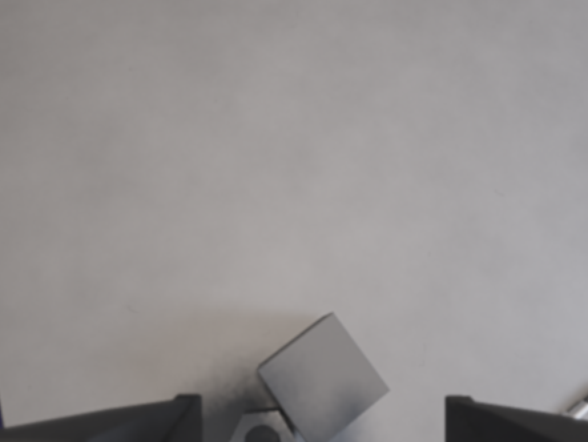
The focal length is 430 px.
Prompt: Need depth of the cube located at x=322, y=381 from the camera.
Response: The depth is 0.244 m.

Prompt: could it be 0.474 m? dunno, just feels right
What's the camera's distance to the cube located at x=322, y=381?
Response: The camera is 0.244 m from the cube located at x=322, y=381.

